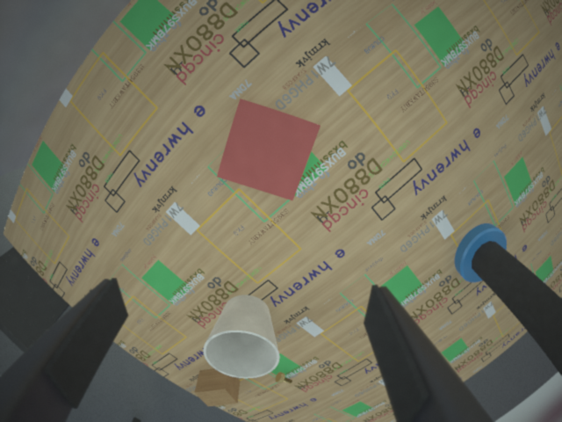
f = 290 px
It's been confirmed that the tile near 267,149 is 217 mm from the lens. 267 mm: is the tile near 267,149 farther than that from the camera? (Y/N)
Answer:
N
